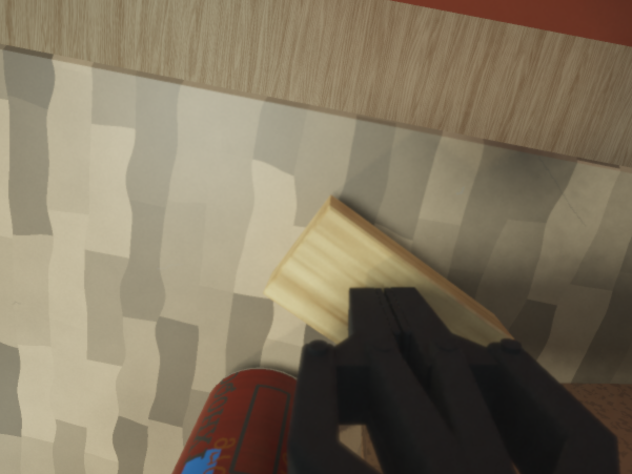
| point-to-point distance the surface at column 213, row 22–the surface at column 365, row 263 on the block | 102.9cm |
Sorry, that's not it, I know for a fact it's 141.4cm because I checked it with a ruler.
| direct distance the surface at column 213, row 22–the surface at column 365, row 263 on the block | 141.4cm |
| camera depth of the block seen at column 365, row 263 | 17.8cm |
